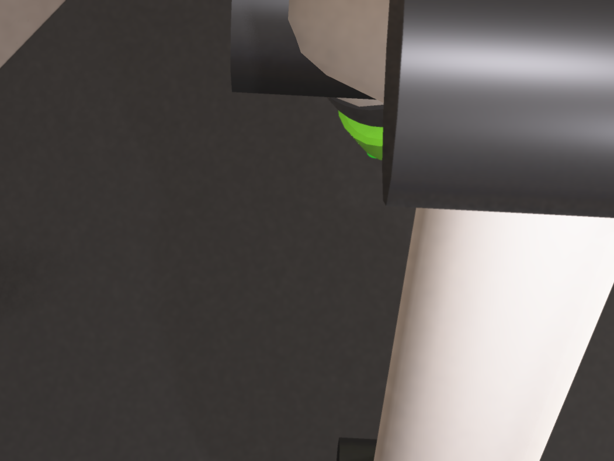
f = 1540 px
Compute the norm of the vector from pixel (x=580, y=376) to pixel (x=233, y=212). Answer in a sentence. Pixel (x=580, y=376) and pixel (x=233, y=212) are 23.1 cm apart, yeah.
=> It comes to 23.1 cm.
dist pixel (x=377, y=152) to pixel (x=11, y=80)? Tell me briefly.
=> 37 cm
